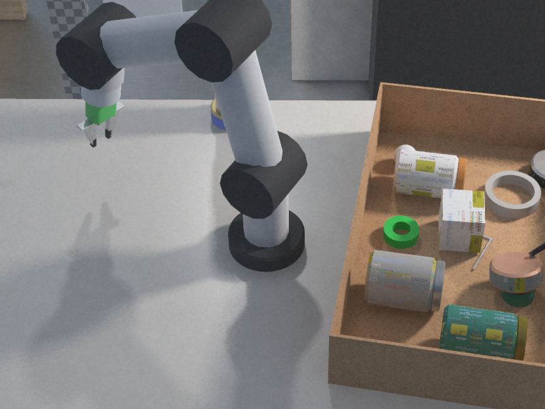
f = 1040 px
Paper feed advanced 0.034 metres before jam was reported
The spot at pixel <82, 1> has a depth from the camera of 3.1 metres.
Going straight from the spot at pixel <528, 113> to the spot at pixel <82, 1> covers 1.7 metres.
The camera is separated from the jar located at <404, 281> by 1.7 metres.
